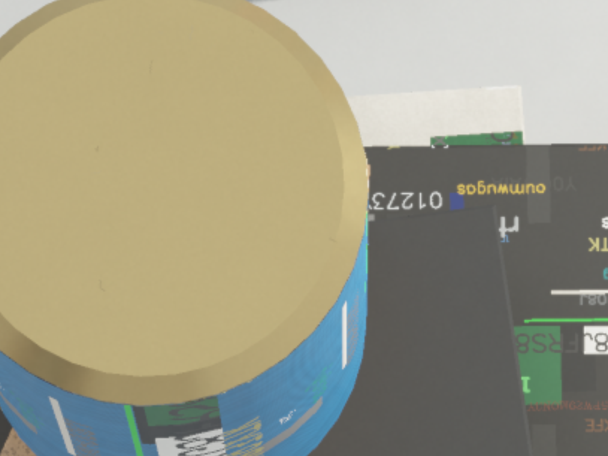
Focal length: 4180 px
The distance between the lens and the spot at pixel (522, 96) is 1.04 m.
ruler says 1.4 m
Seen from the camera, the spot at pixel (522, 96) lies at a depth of 1.4 m.
